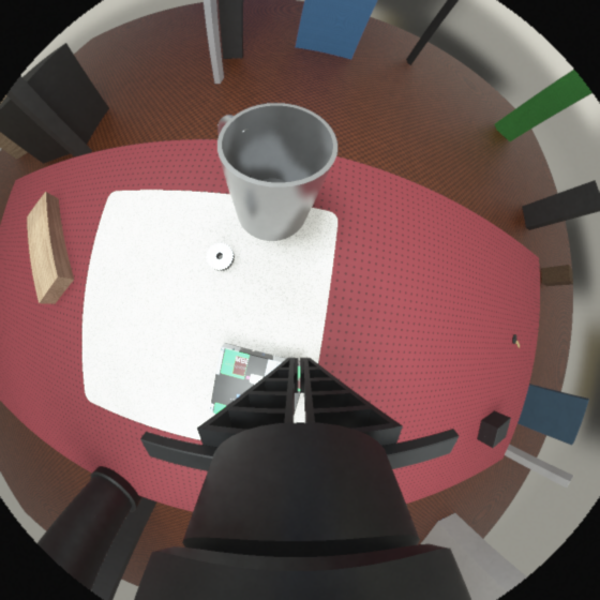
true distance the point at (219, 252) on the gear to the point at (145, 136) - 135.9 cm.
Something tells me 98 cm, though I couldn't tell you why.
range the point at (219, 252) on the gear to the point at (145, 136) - 135.9 cm.
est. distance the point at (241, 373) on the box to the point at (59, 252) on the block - 29.6 cm.
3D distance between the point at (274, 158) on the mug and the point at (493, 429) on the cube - 51.6 cm.
